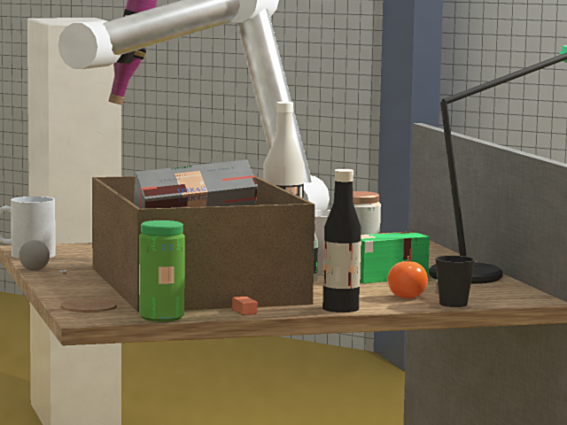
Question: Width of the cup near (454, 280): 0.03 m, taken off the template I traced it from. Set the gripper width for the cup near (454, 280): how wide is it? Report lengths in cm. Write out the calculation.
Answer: Real span = 3.0 cm (as stated)
There's nothing to calculate: the width is 3.0 cm.
